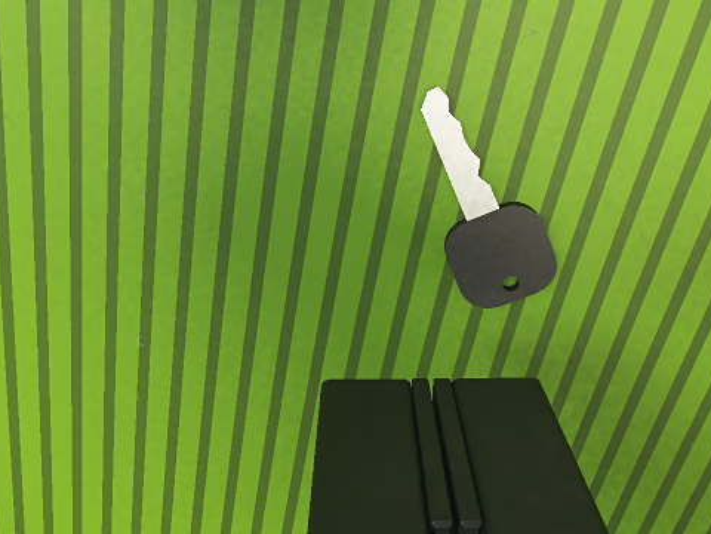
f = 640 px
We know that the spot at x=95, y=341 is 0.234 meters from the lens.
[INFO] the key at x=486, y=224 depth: 0.202 meters
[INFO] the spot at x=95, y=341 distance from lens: 0.234 meters
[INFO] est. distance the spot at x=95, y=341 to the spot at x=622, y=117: 0.195 meters
